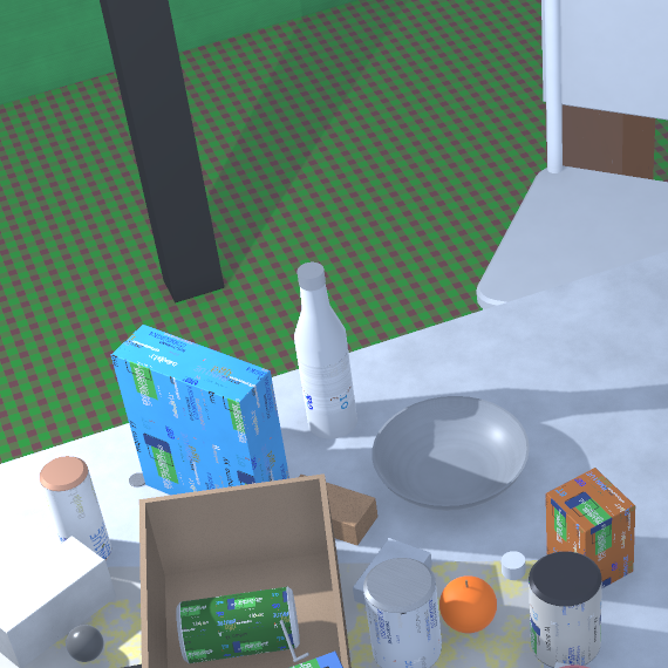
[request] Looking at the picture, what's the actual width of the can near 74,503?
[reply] 0.05 m
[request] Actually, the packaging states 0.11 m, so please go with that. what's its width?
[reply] 0.11 m
